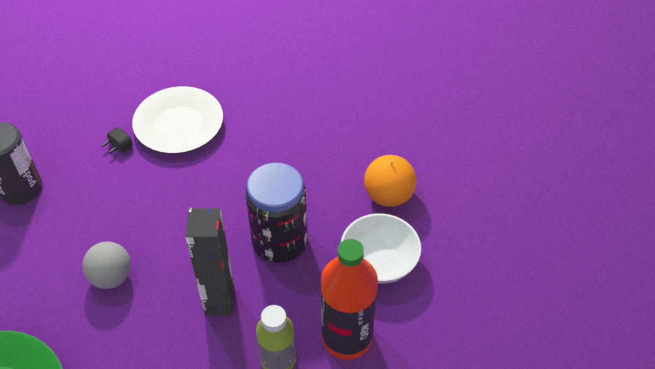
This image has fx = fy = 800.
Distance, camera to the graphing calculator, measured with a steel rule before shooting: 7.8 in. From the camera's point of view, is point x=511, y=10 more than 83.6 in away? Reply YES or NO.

NO

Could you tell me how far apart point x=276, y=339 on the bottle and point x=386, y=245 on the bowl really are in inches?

10.4 in

